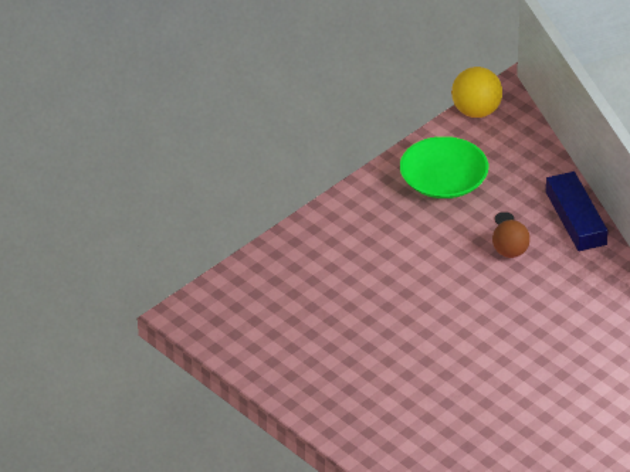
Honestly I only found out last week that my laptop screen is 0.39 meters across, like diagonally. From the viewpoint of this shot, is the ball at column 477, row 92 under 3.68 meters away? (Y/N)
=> Y
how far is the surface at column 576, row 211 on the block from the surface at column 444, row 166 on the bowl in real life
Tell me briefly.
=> Somewhere around 0.17 meters.
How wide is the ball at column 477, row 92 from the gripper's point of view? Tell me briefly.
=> Something like 0.05 meters.
